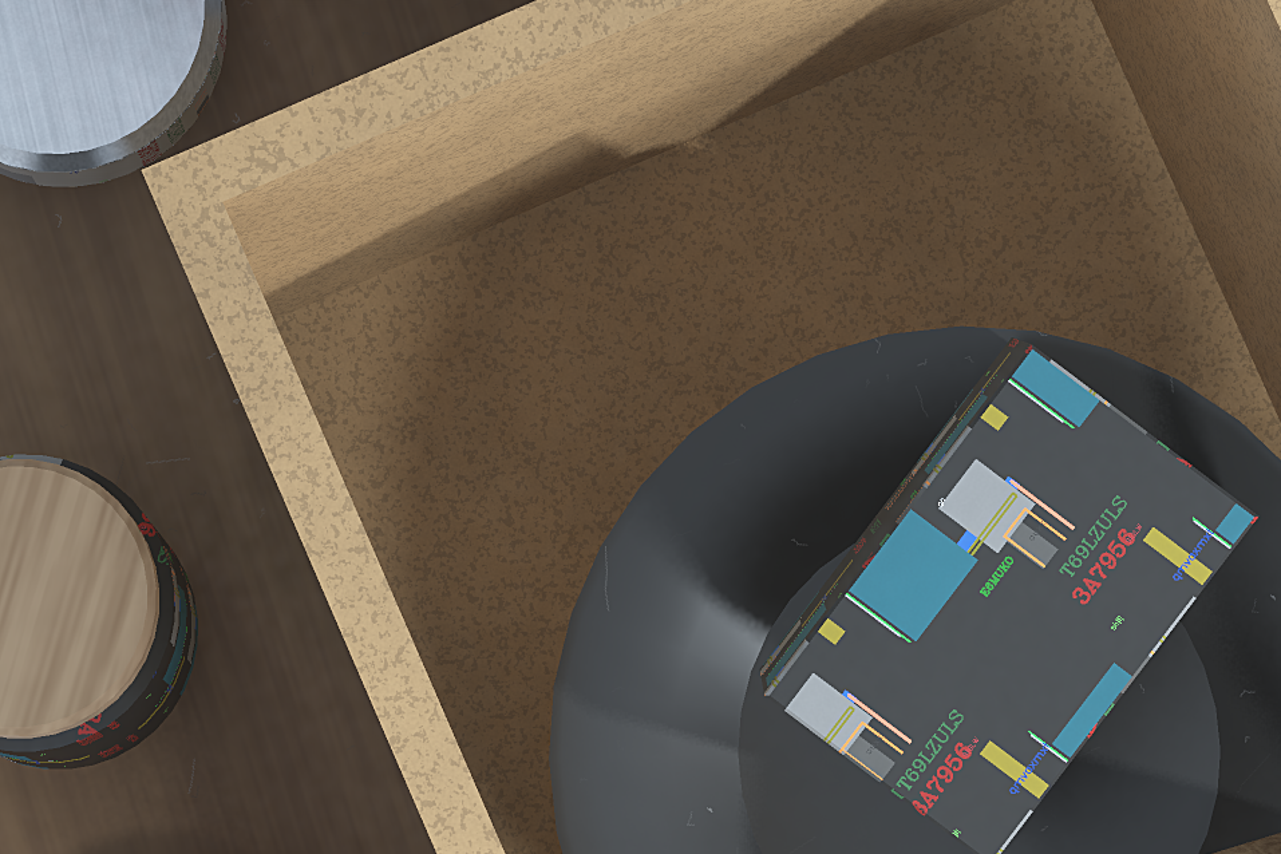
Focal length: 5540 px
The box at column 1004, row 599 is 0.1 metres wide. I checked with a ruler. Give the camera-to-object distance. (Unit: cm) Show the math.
Physical span ≈ 10.0 cm (from the question)
Edges: (870, 775), (1136, 425)
Apparent span = √((1136 - 870)² + (775 - 425)²) = 440 px
Distance = focal length · physical span / apparent span = 5540 · 10.0 / 440 = 125.9 cm
